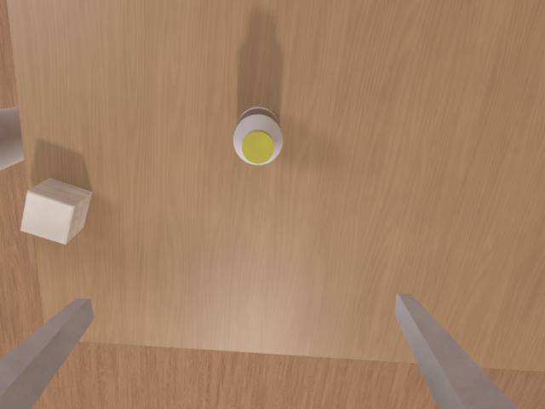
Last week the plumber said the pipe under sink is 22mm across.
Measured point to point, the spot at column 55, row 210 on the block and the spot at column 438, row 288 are 503mm apart.
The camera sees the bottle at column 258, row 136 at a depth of 353mm.
